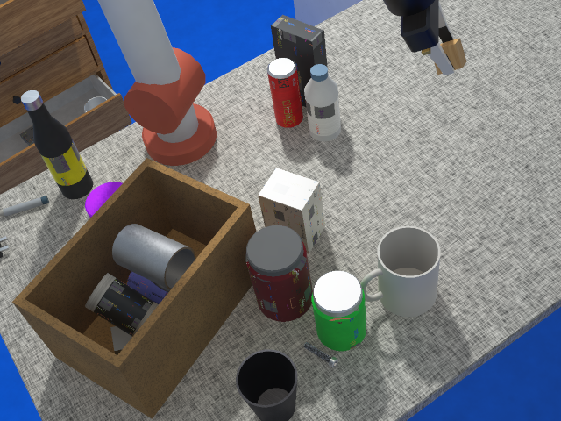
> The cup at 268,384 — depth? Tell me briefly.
About 1.076 meters from the camera.
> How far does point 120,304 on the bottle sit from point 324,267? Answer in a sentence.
I'd say 0.337 meters.
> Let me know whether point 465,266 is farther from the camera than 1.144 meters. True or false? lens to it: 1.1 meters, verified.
false
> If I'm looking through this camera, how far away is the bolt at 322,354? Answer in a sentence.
It's 1.027 meters away.
